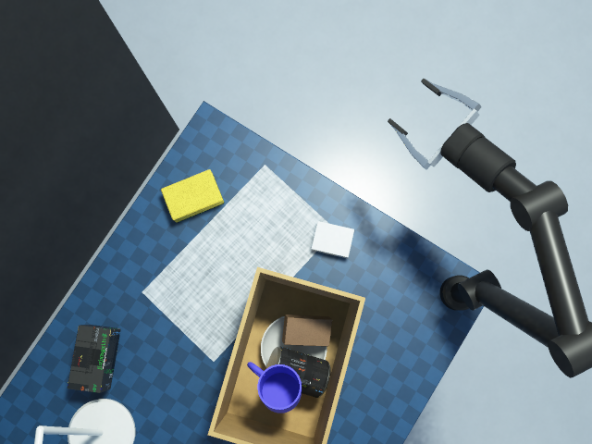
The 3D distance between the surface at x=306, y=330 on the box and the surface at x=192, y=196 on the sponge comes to 37 centimetres.
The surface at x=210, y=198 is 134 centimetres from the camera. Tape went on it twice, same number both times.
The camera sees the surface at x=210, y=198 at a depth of 134 centimetres.
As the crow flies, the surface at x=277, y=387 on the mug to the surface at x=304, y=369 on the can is 7 centimetres.
